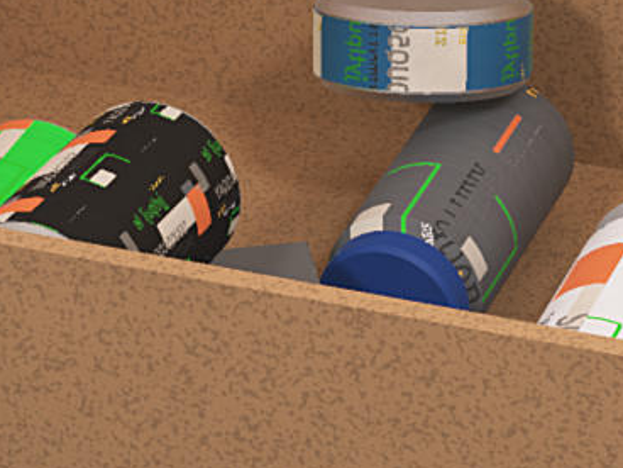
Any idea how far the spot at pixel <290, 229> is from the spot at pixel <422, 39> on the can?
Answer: about 0.12 metres
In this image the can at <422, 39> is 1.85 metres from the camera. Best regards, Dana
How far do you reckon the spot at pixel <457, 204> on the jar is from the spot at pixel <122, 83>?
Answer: about 0.27 metres
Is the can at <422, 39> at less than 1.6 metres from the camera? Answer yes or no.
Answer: no
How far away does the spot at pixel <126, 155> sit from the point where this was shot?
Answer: about 1.7 metres
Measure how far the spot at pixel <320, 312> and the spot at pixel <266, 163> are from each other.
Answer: about 0.45 metres
